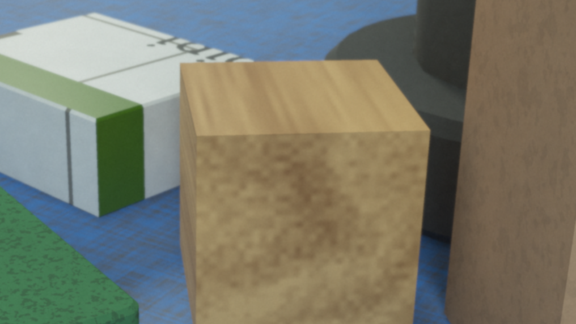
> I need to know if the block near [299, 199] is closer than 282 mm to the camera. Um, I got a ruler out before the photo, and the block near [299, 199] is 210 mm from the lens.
yep
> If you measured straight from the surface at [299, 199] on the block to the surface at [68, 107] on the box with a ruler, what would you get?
79 mm
